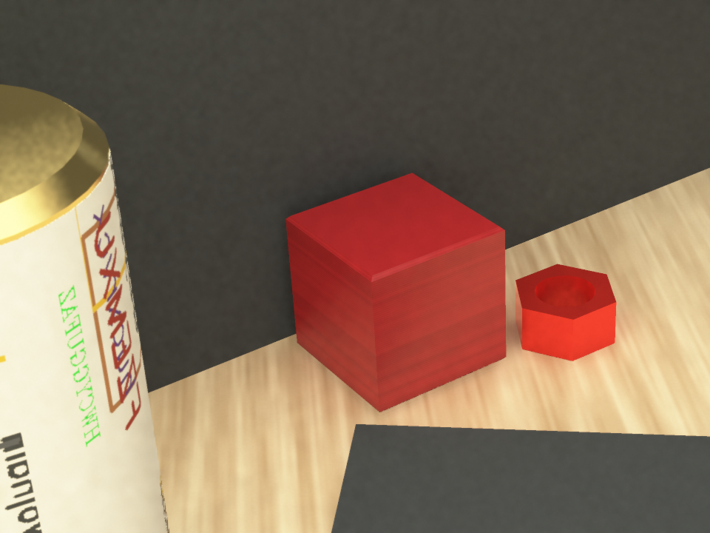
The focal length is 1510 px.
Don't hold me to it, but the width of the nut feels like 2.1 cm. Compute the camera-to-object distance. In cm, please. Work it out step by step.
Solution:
Actual size ≈ 2.7 cm
Opposite edges: (515, 312), (615, 312)
Size in the image = 615 - 515 = 100 px
Distance from the camera = focal length · actual size / size in the image = 1510 · 2.7 / 100 = 40.8 cm
